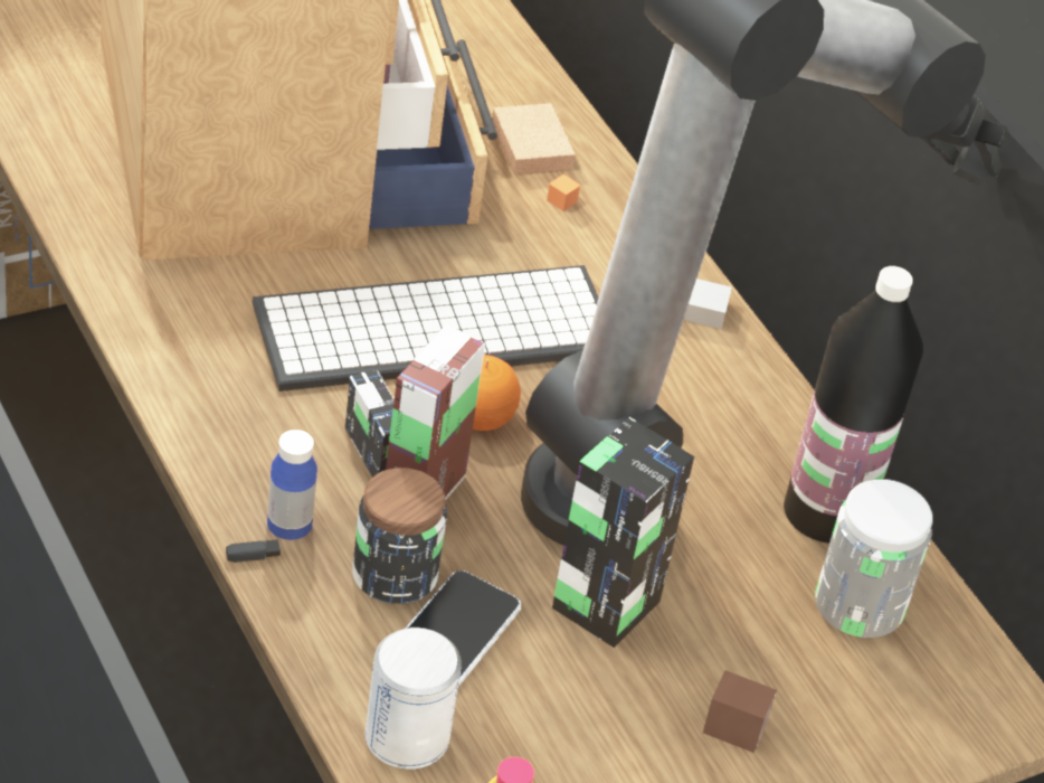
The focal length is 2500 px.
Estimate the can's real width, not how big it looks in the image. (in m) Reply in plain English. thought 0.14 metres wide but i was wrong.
For the can, the width is 0.07 metres.
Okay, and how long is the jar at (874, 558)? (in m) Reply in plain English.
Along its longest axis, the jar at (874, 558) measures 0.15 metres.
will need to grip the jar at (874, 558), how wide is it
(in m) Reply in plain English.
In reality, the jar at (874, 558) is 0.09 metres wide.
